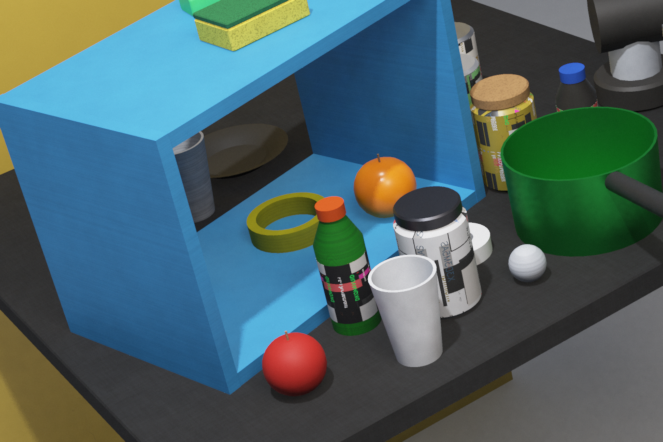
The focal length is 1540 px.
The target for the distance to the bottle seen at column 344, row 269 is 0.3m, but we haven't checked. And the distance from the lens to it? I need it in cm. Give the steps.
Actual size ≈ 5.2 cm
Endpoints: (319, 271), (368, 260)
Size in the image = sqrt((368 - 319)^2 + (271 - 260)^2) = 50 px
Depth = focal length * actual size / size in the image = 1540 * 5.2 / 50 = 160.2 cm
